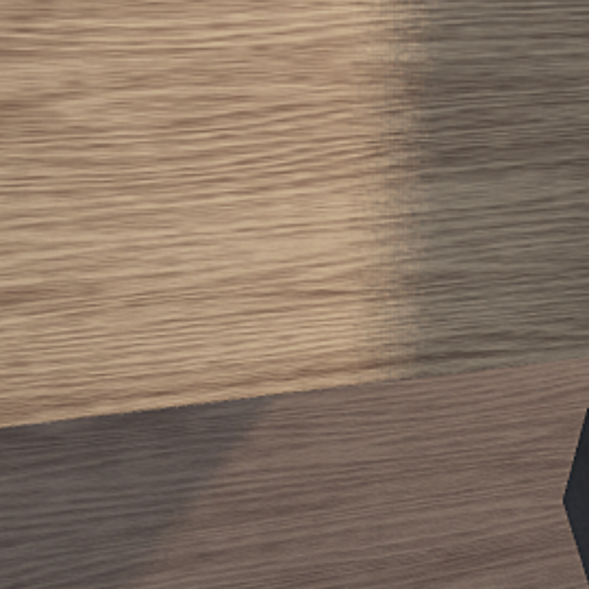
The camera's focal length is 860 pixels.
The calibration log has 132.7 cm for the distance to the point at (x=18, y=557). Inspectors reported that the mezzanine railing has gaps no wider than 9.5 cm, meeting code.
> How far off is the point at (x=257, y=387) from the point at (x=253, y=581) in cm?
103.2 cm.
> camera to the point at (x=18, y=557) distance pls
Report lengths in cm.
132.7 cm.
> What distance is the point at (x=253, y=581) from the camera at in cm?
144.3 cm.
